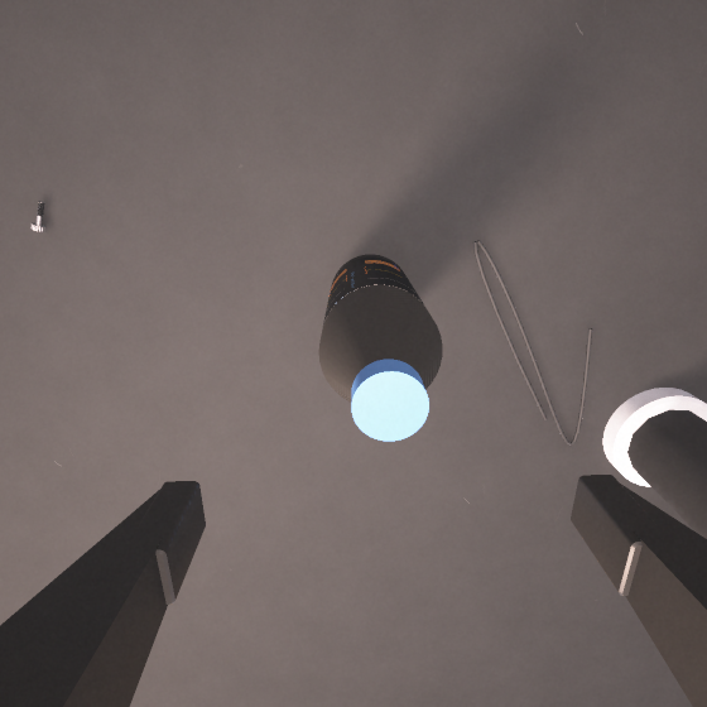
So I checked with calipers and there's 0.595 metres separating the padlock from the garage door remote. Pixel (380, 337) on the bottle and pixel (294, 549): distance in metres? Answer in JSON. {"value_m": 0.329}
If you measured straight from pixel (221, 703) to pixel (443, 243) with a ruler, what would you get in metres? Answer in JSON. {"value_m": 0.568}
